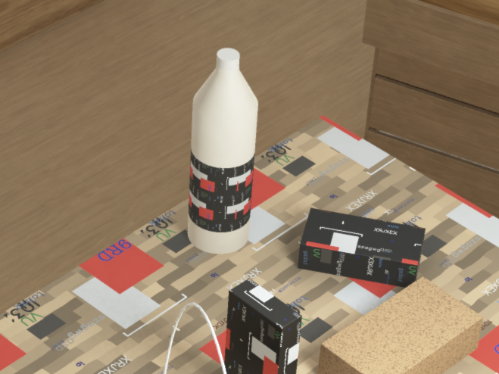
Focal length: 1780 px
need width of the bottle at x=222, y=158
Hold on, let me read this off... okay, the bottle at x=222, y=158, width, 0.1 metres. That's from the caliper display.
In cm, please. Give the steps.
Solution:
Actual size ≈ 10.0 cm (as stated)
So the width is 10.0 cm.
